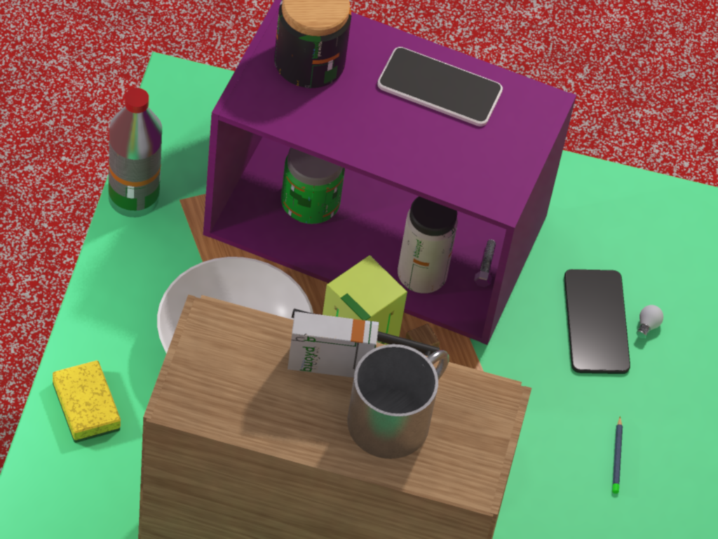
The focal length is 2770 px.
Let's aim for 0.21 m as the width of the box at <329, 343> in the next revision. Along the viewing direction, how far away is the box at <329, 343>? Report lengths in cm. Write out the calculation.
Actual size ~ 8.4 cm
Opposite edges: (291, 340), (370, 350)
Size in pixels = sqrt((370 - 291)**2 + (350 - 340)**2) = 80 px
Depth = focal length * actual size / size in pixels = 2770 * 8.4 / 80 = 290.9 cm
